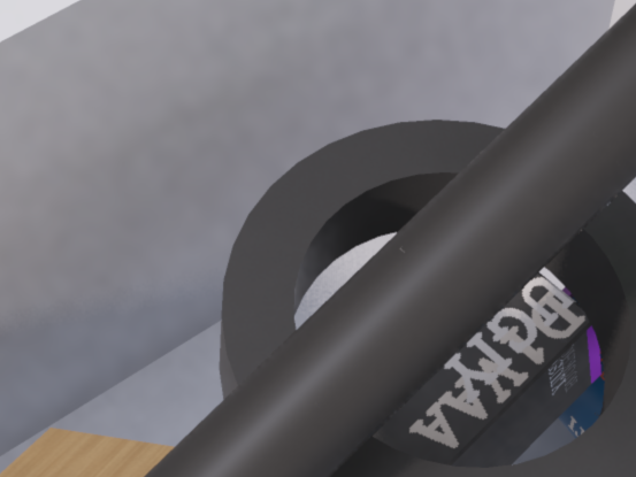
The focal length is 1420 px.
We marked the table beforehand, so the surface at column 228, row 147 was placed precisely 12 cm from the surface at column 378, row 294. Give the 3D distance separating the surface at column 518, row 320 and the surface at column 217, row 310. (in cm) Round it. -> approx. 12 cm
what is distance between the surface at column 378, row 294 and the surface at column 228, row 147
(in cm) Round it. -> 12 cm
